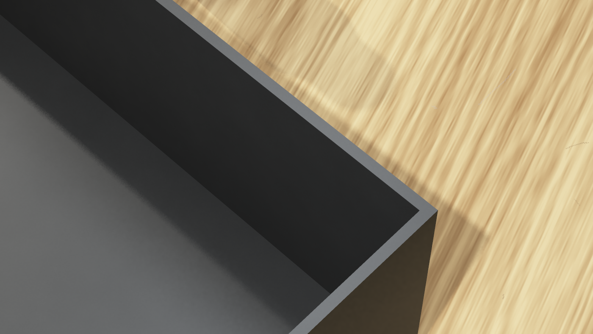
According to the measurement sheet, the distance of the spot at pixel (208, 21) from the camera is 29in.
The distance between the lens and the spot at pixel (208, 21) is 29in.
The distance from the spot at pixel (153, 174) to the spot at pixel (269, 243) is 2.5in.
